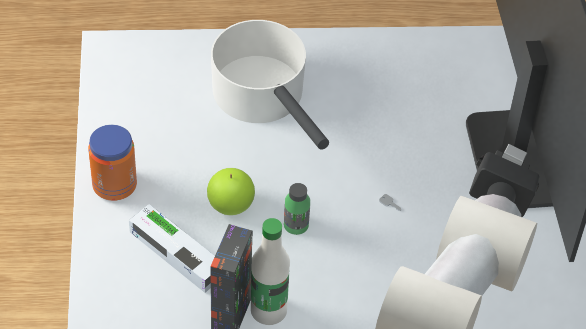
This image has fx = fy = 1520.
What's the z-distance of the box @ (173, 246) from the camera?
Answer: roughly 2.52 m
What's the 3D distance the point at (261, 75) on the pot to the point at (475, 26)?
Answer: roughly 0.43 m
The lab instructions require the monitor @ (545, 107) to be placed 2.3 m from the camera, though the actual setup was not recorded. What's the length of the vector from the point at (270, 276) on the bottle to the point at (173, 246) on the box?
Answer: roughly 0.23 m
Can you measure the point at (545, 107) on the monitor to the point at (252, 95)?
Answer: roughly 0.52 m
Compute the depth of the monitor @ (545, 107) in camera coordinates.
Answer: roughly 2.52 m
